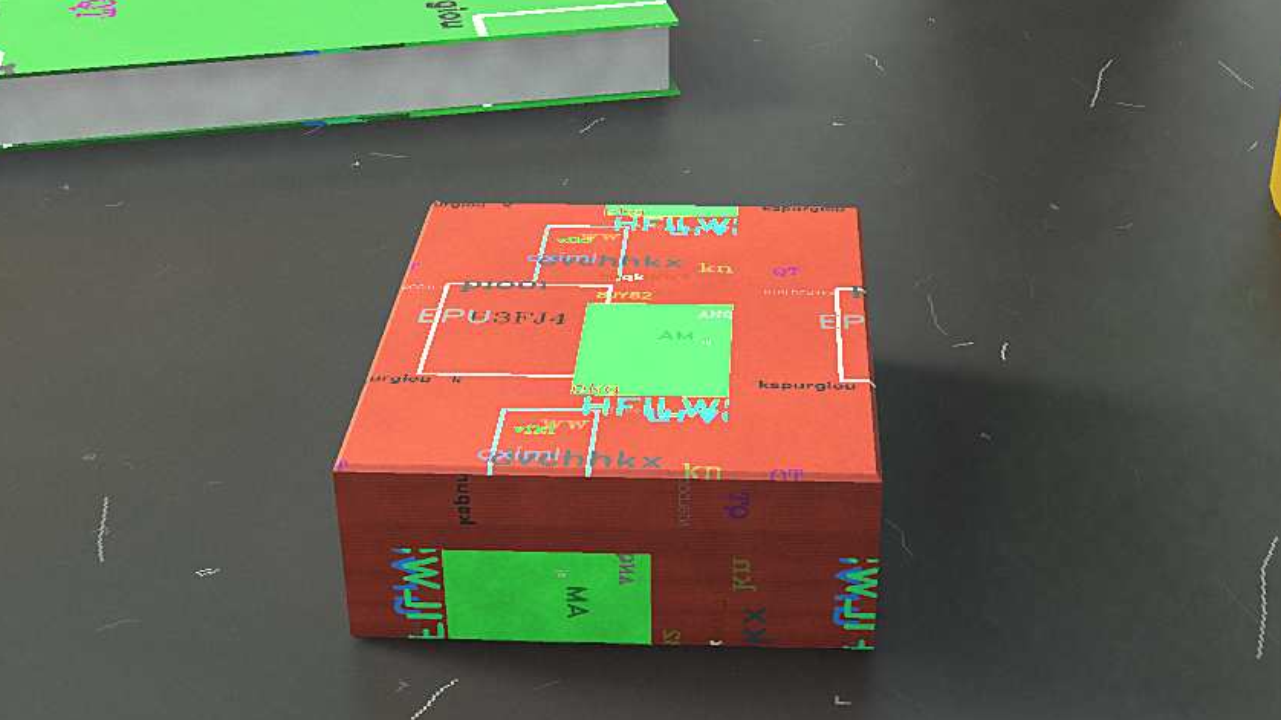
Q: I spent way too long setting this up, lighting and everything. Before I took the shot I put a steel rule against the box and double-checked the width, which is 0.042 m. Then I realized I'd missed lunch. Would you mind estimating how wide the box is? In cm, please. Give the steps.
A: Physical size ≈ 4.2 cm (given)
So the width is 4.2 cm.
